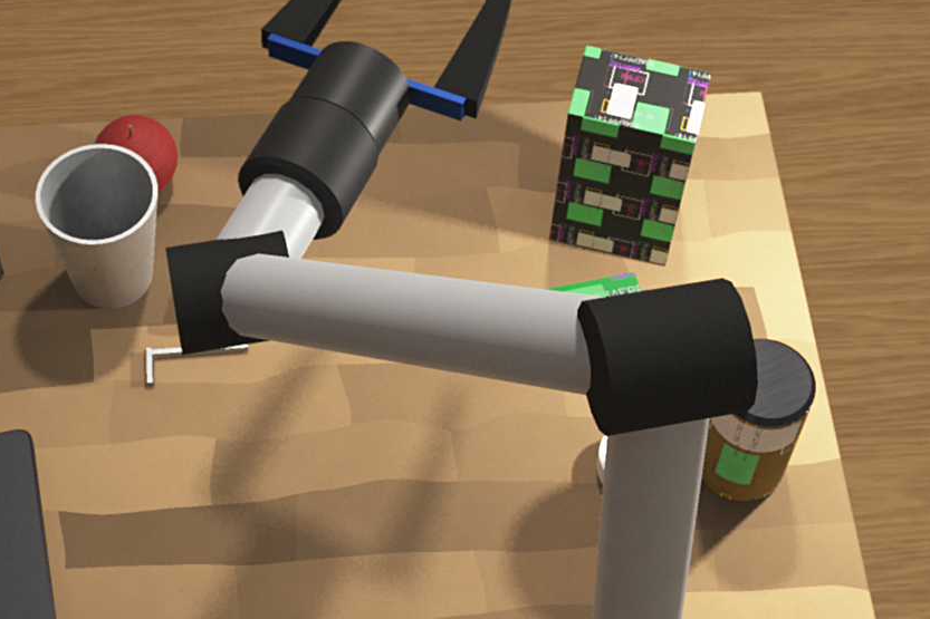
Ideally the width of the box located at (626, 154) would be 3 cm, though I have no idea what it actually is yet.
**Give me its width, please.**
9 cm

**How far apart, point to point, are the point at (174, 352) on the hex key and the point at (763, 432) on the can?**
43 cm

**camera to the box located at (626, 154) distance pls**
138 cm

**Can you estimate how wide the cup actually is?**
8 cm

